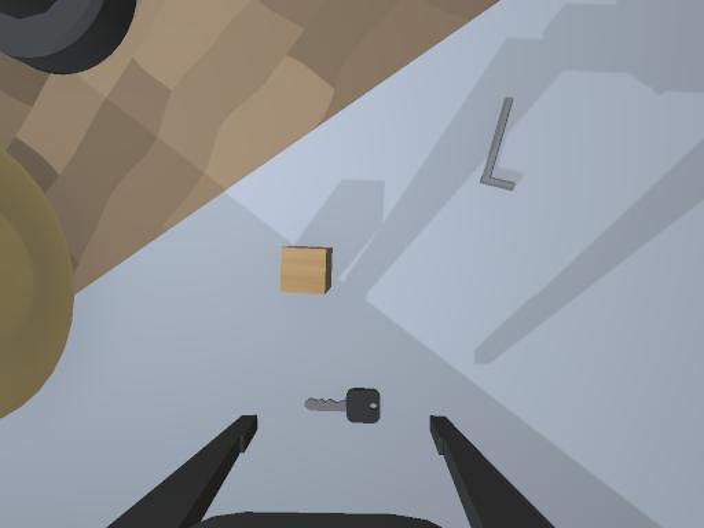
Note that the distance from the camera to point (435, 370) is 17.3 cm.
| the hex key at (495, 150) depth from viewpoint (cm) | 15.8 |
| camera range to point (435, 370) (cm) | 17.3 |
